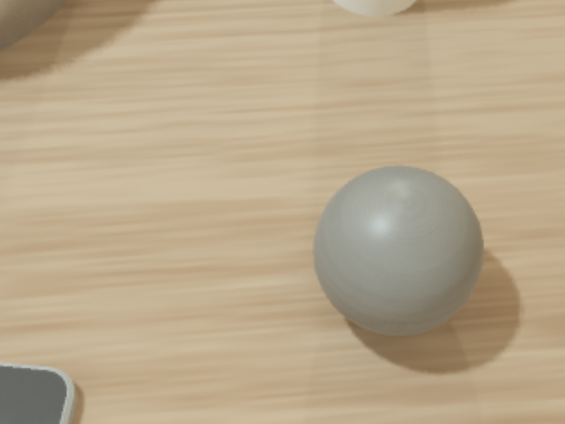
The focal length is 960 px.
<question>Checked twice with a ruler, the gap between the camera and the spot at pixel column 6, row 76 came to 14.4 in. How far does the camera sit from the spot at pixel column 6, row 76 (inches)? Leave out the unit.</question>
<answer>14.4</answer>
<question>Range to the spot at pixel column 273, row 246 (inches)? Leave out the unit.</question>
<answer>12.8</answer>
